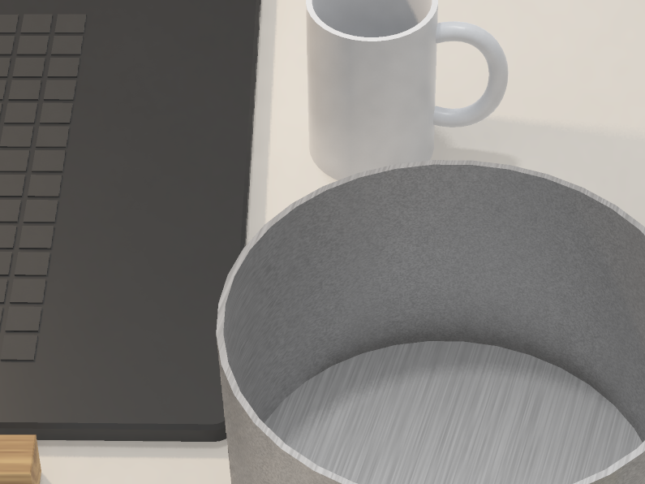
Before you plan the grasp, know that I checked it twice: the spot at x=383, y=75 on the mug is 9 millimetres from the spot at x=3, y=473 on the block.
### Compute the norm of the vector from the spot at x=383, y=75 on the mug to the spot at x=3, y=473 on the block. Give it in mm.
About 279 millimetres, going by the photo. Is 9 millimetres a typo?

